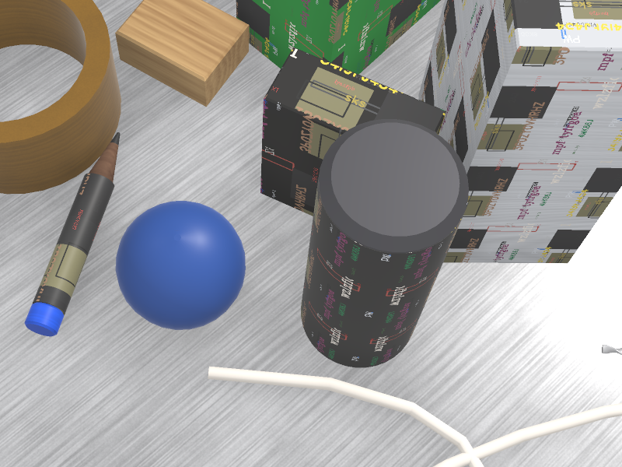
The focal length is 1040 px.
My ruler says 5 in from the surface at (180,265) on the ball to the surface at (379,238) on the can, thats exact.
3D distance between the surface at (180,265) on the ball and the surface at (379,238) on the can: 5 in.
